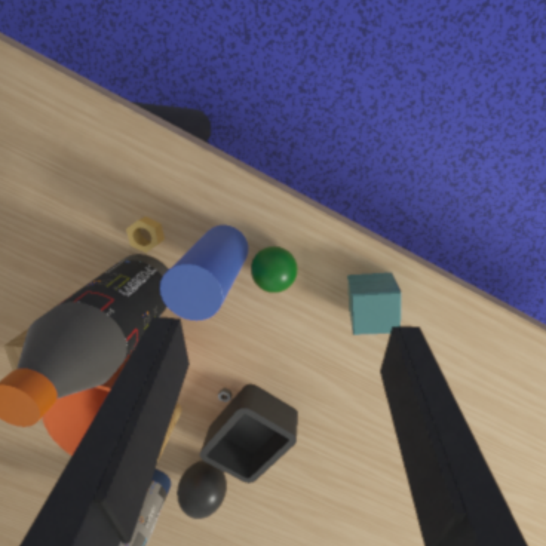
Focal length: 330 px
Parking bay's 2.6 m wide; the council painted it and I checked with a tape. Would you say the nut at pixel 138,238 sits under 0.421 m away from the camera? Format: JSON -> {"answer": true}
